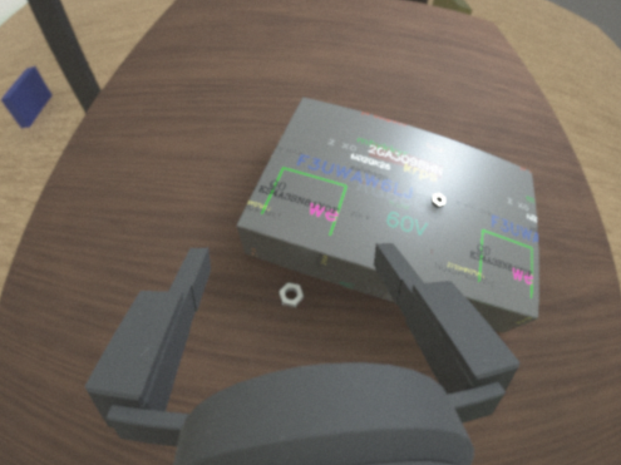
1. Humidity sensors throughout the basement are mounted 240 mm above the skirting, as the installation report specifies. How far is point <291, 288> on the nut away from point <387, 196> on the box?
roughly 103 mm
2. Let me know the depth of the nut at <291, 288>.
roughly 253 mm
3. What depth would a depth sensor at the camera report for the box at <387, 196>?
roughly 242 mm
